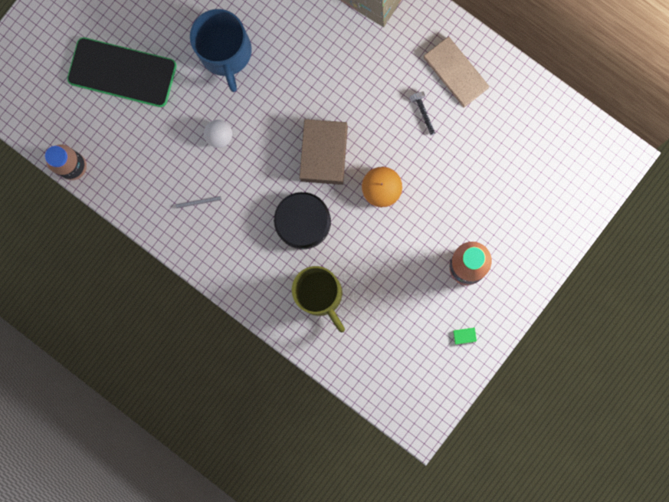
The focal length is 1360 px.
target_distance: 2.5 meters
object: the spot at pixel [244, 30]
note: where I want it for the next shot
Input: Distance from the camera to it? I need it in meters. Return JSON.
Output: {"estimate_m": 2}
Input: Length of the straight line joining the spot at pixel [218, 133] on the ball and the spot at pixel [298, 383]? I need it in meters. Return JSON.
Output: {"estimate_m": 1}
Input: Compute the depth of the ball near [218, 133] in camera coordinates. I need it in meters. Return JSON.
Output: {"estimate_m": 2}
